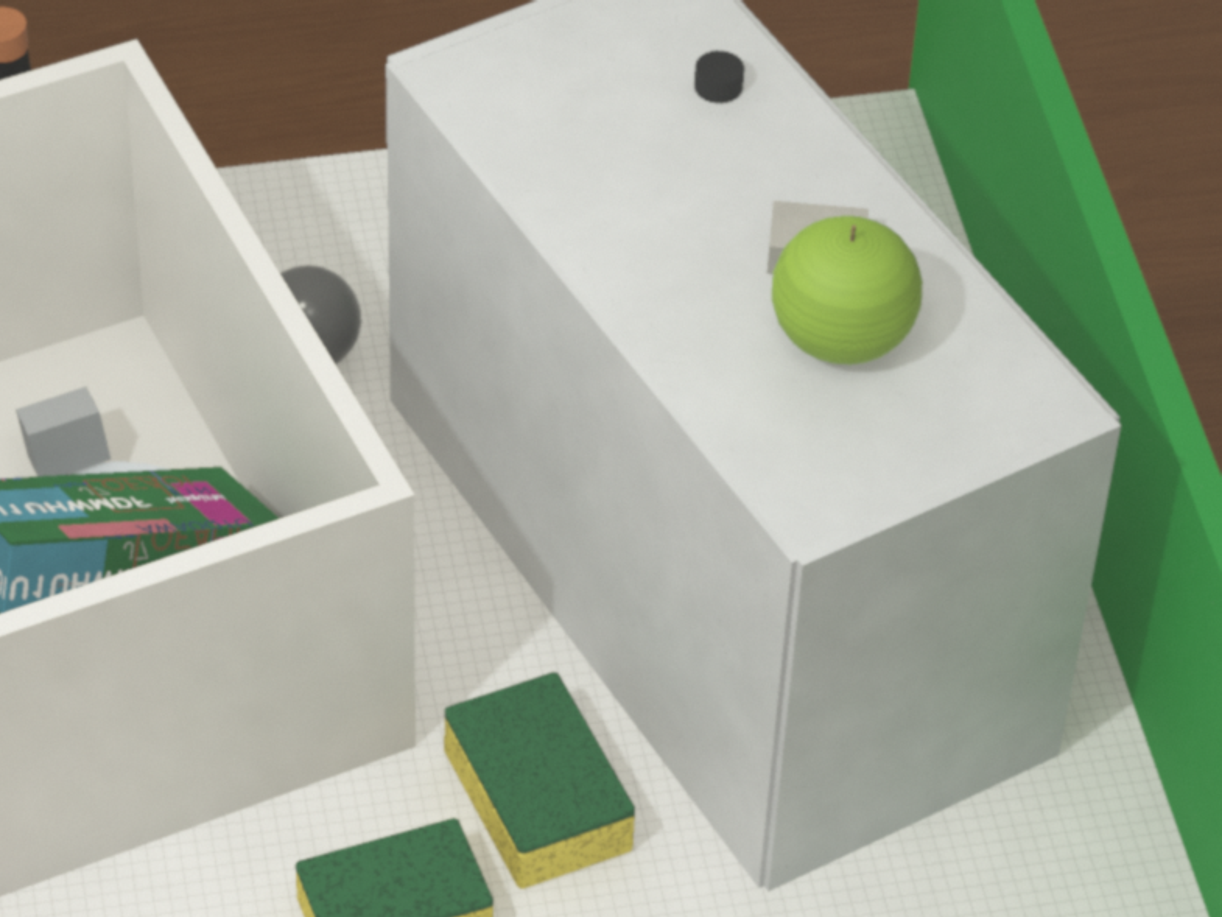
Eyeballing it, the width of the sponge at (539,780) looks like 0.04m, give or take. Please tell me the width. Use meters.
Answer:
0.08
